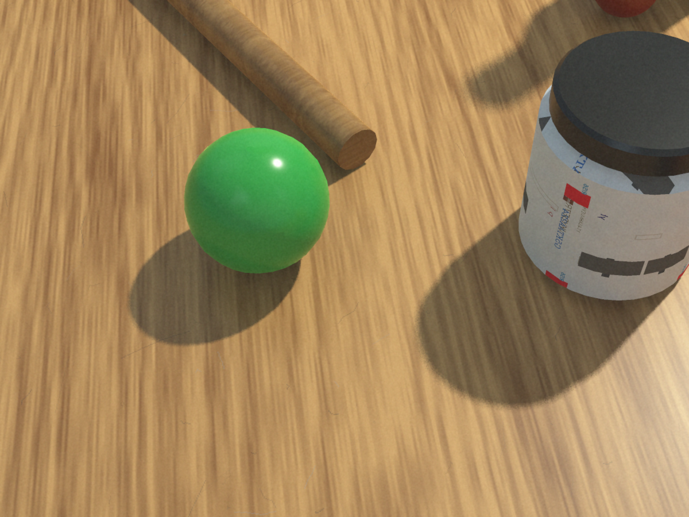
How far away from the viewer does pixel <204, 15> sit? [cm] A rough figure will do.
55 centimeters
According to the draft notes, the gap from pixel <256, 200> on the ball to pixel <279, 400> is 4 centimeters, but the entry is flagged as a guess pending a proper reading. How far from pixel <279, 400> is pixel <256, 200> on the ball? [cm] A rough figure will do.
9 centimeters
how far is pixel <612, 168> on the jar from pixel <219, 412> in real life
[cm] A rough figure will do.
19 centimeters
